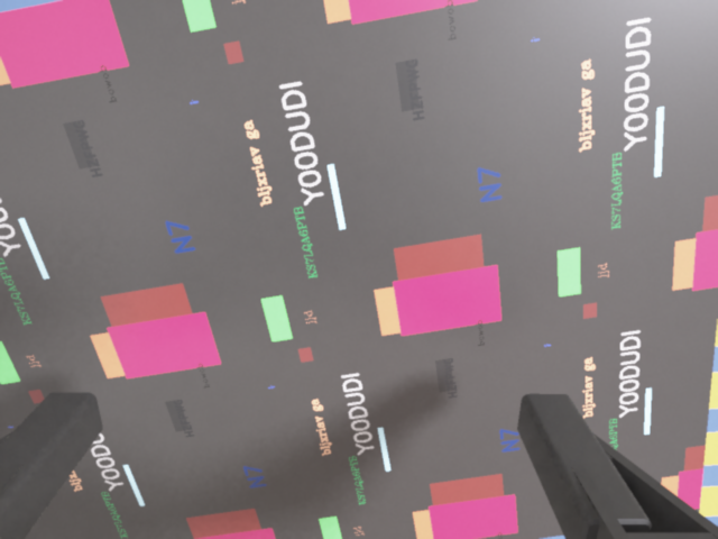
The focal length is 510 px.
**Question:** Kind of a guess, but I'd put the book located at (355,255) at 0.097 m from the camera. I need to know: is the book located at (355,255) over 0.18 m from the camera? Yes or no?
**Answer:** no

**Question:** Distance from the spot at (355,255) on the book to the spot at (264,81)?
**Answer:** around 0.042 m

